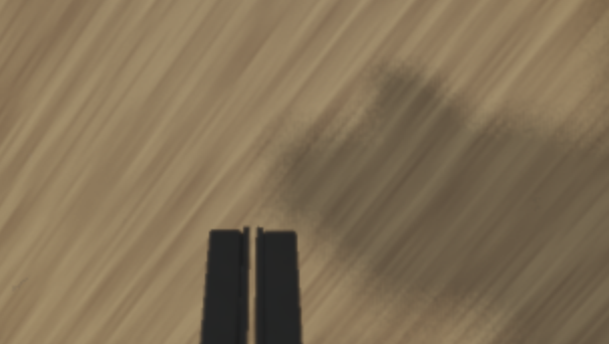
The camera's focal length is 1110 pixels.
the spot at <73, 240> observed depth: 13.1 inches.
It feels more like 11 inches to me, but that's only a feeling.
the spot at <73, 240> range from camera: 13.1 inches.
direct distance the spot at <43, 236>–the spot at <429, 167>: 4.6 inches.
